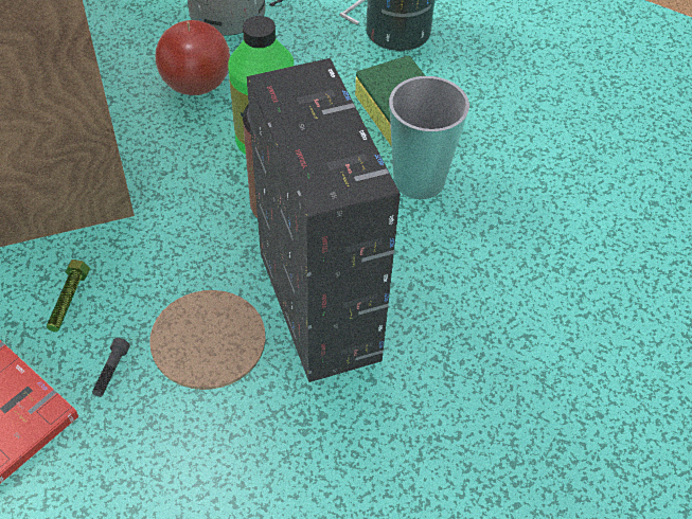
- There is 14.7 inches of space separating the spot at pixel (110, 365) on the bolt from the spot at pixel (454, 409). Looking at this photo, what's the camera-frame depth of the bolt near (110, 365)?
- 39.6 inches
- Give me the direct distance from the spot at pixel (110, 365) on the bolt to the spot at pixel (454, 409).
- 14.7 inches
